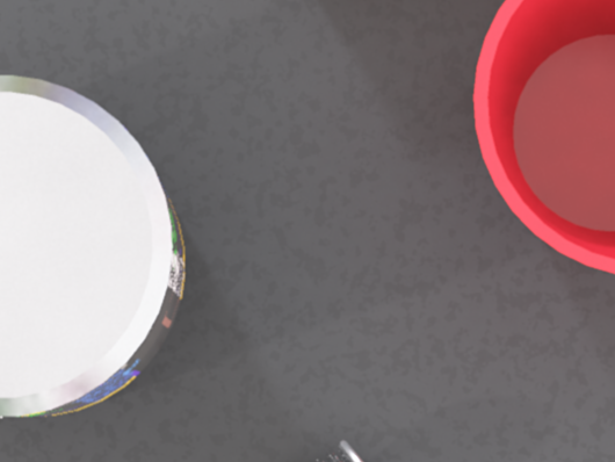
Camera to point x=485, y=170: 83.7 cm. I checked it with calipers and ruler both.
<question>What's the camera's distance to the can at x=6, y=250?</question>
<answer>The z-distance from the camera to the can at x=6, y=250 is 72.5 cm.</answer>
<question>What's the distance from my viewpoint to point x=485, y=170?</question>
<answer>Seen from the camera, point x=485, y=170 lies at a depth of 83.7 cm.</answer>
